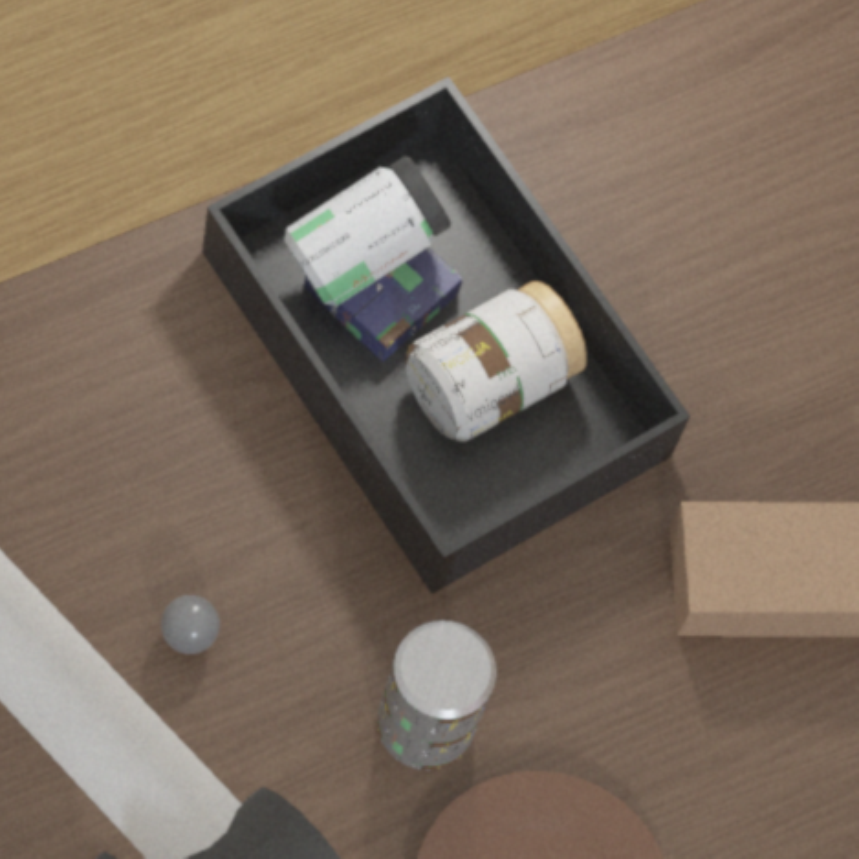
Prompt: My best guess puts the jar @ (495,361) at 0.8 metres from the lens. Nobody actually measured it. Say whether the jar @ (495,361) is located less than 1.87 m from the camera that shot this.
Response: No.

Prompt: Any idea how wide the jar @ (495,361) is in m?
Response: 0.08

